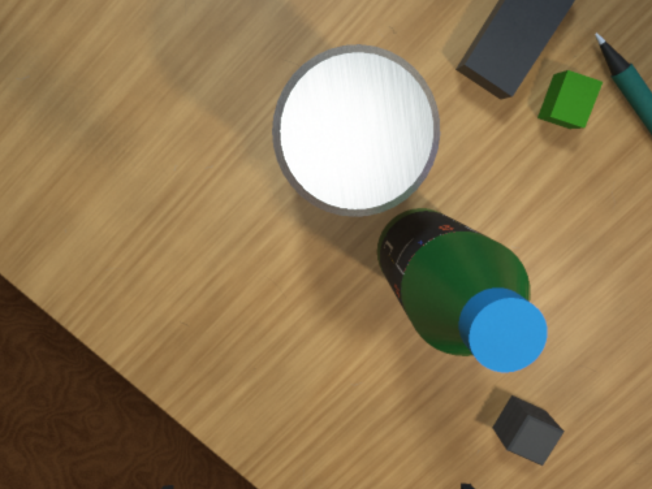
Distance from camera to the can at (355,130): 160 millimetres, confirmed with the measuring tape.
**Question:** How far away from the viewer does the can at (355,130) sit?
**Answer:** 160 millimetres

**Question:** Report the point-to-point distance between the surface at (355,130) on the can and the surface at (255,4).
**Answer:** About 115 millimetres

